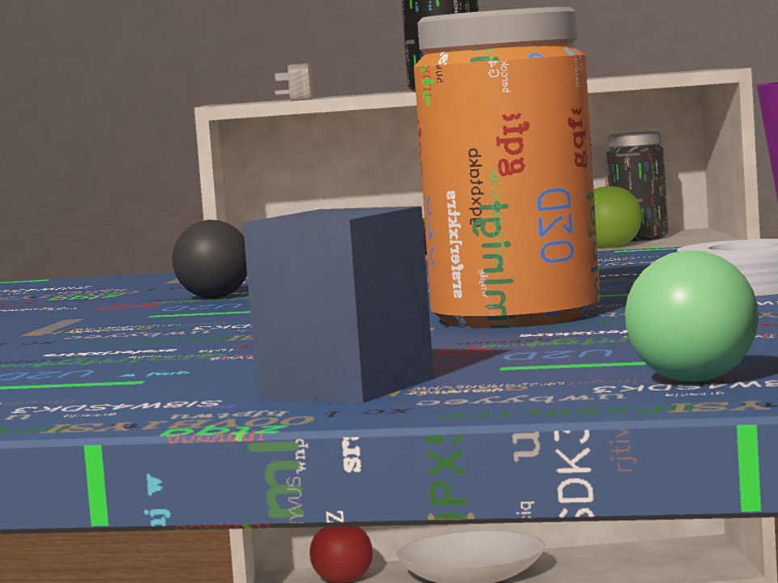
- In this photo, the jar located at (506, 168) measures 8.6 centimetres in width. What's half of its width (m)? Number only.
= 0.043
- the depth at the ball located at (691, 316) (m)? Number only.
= 0.749
